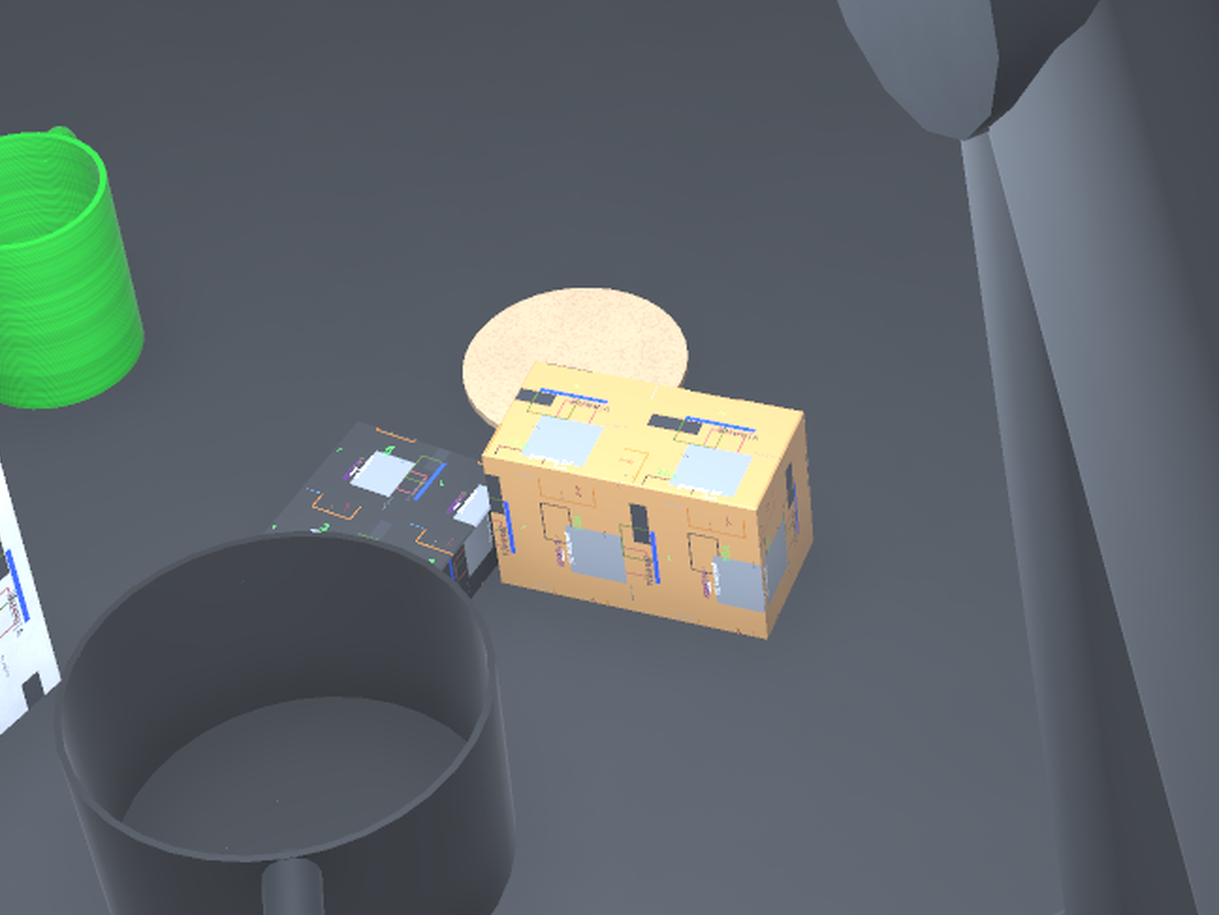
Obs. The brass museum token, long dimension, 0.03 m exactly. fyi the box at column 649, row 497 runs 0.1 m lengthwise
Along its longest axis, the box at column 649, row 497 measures 0.1 m.
